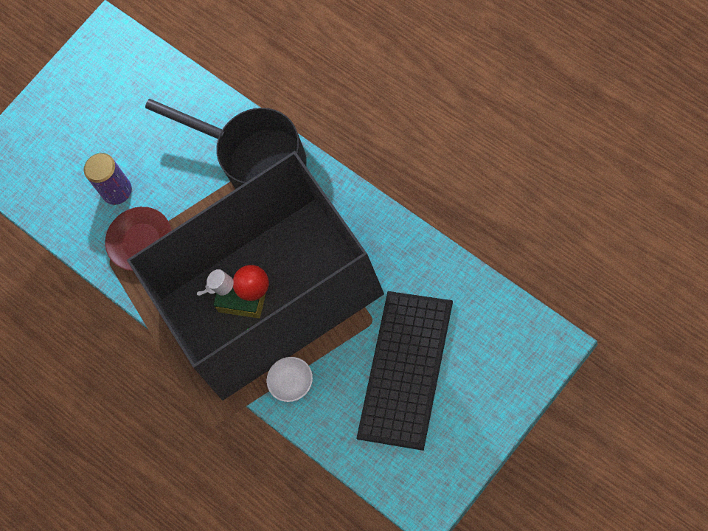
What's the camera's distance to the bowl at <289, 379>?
2.96 m
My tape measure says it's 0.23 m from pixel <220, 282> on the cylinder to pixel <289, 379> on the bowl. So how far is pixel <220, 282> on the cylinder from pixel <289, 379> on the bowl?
0.23 m
